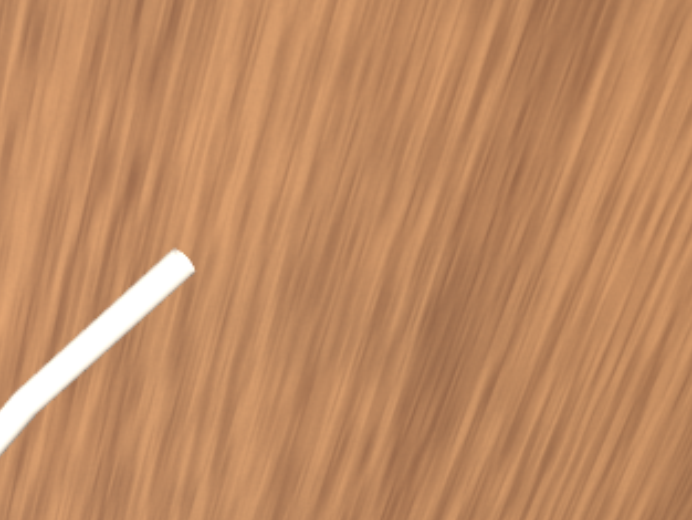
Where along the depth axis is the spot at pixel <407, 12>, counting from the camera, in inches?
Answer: 5 inches
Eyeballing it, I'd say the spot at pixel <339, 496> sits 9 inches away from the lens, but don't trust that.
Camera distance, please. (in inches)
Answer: 6 inches
